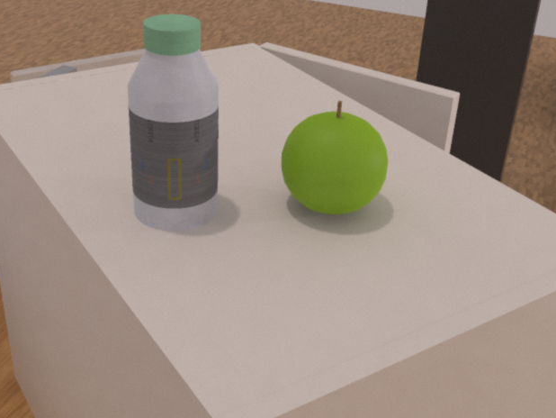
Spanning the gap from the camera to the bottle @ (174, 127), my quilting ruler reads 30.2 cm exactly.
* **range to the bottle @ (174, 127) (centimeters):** 30.2
